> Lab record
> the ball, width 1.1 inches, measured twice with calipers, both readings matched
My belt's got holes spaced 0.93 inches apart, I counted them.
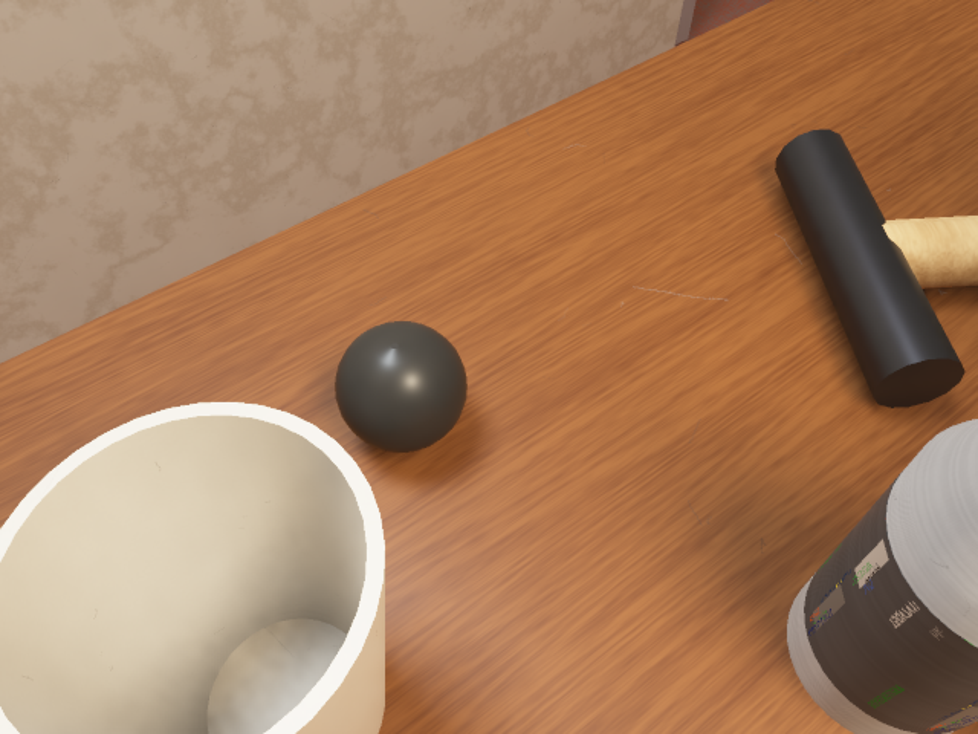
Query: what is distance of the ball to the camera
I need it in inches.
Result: That's 6.3 inches.
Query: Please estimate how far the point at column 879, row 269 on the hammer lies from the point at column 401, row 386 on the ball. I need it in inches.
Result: It comes to 4.7 inches.
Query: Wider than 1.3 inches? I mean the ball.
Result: no
